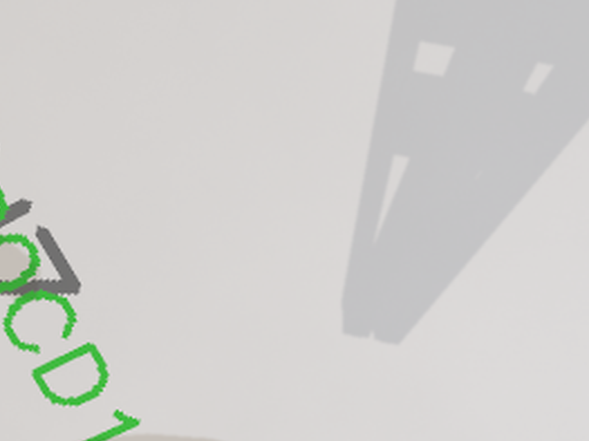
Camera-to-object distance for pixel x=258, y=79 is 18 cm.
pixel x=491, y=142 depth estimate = 17.7 cm
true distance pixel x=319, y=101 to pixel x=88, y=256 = 5.1 cm
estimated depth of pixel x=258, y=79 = 18 cm
